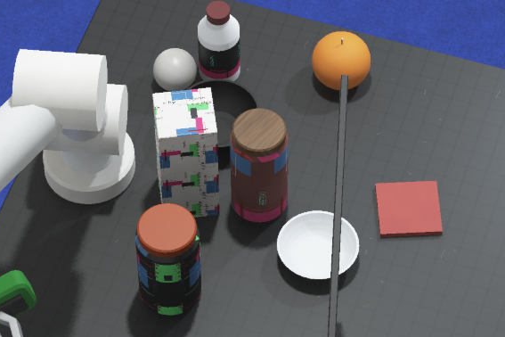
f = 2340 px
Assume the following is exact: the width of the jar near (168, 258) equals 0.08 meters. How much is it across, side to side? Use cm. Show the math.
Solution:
True size ≈ 8.0 cm, as given
Answer: 8.0 cm
